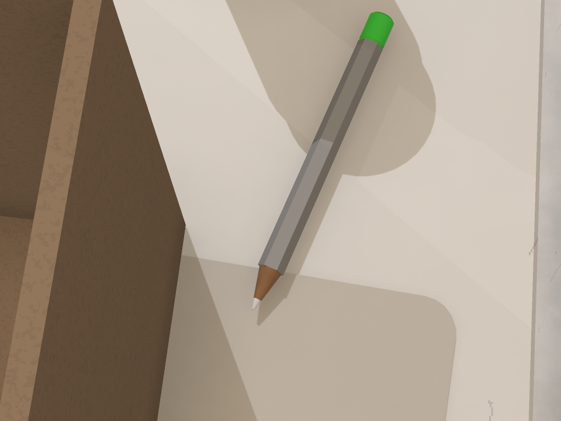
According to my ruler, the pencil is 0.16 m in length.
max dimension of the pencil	0.16 m
